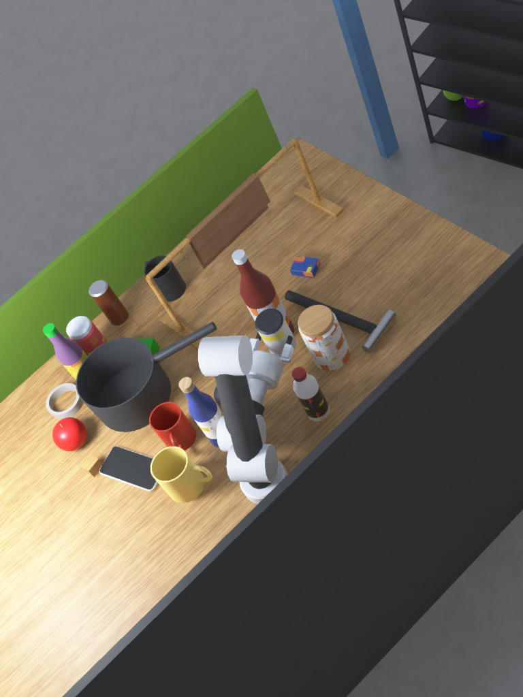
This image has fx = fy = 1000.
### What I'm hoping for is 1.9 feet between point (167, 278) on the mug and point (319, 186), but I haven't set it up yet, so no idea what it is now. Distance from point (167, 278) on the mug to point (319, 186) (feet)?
~1.6 feet

